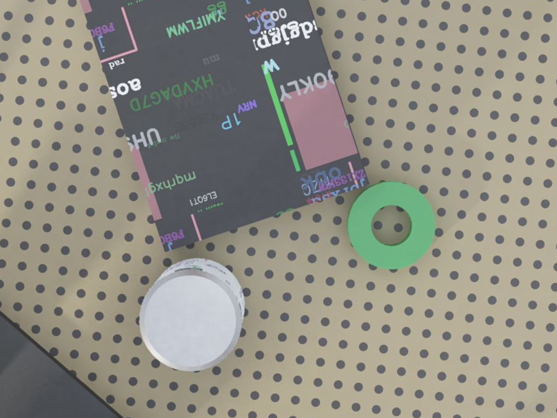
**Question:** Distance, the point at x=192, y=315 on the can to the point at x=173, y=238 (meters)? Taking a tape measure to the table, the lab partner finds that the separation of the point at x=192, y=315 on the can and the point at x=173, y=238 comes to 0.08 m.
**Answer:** 0.08

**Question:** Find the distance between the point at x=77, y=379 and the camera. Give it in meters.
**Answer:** 1.1

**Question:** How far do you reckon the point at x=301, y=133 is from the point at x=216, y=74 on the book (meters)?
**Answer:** 0.07

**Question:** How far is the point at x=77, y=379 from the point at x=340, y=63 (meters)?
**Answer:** 0.28

